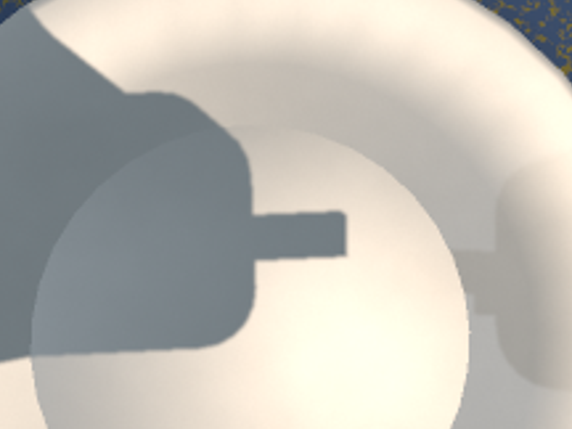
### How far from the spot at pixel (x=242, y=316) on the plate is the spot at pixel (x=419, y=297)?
Approximately 5.4 centimetres

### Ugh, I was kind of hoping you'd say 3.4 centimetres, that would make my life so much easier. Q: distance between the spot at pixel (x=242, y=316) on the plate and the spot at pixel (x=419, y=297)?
Approximately 5.4 centimetres

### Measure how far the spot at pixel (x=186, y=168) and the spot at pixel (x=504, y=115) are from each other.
Approximately 9.2 centimetres

